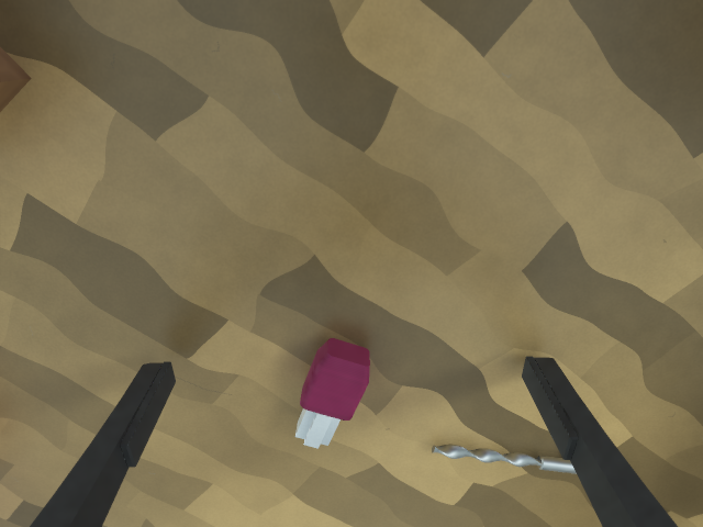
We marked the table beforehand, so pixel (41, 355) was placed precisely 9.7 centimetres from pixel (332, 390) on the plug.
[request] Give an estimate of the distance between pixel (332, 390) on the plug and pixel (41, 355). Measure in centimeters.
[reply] 9.7 cm
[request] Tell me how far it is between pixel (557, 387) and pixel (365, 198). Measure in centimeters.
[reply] 7.6 cm
